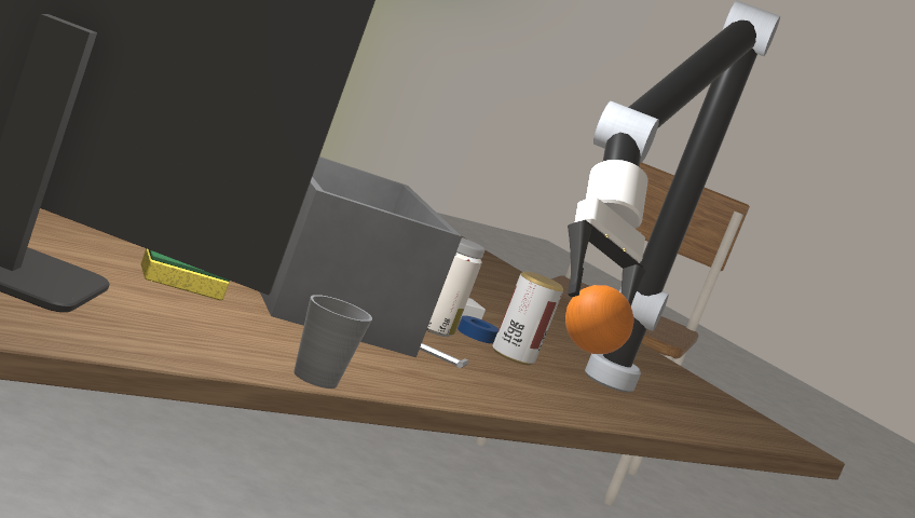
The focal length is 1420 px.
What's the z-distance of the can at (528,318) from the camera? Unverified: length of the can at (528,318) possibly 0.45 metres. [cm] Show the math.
Real span ≈ 12.7 cm
Edges: (511, 359), (544, 276)
Apparent span = √((544 − 511)² + (359 − 276)²) = 89 px
Depth = focal length × real span / apparent span = 1420 × 12.7 / 89 = 202.6 cm
